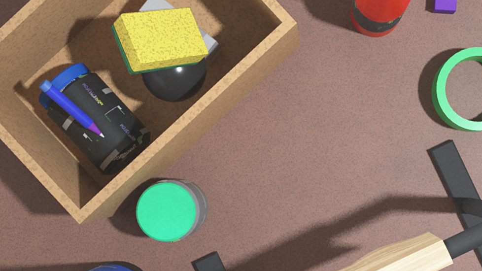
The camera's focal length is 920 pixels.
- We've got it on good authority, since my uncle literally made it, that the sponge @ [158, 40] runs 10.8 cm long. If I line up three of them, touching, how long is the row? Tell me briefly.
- It works out to 32.4 cm.
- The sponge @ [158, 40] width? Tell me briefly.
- The sponge @ [158, 40] measures 7.4 cm across.
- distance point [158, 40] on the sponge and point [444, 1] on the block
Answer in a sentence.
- The straight-line distance between point [158, 40] on the sponge and point [444, 1] on the block is 43 cm.
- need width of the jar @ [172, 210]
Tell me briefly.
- The width across the jar @ [172, 210] works out to 8.2 cm.
